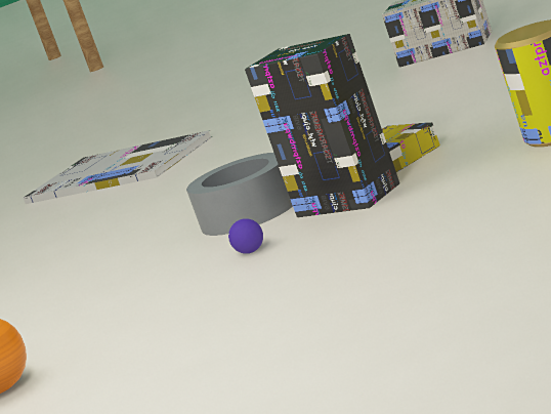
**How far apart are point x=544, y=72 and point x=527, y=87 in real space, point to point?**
2 cm.

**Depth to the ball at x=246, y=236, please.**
161 cm.

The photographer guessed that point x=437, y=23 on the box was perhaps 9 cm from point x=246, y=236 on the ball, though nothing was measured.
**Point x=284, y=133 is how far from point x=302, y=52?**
9 cm.

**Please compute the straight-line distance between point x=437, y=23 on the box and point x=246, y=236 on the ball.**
68 cm.

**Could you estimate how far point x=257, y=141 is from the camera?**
209 cm.

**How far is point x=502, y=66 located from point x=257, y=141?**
52 cm.

